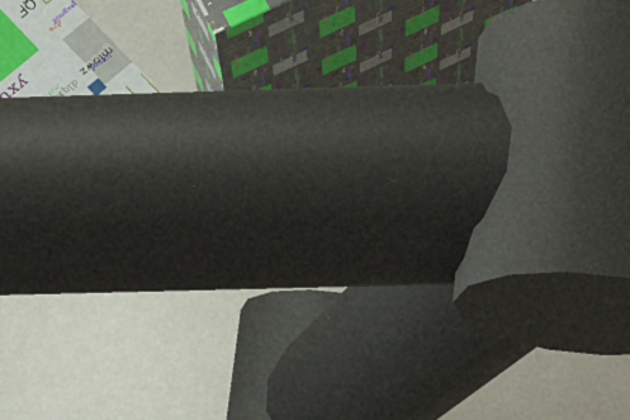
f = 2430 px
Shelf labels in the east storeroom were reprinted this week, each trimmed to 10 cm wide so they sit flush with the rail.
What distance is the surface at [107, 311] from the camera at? ~155.1 cm.
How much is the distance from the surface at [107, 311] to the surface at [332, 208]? ~65.4 cm.
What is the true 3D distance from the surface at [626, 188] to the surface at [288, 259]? ~13.3 cm.
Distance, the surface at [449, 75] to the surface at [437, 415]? ~38.8 cm.
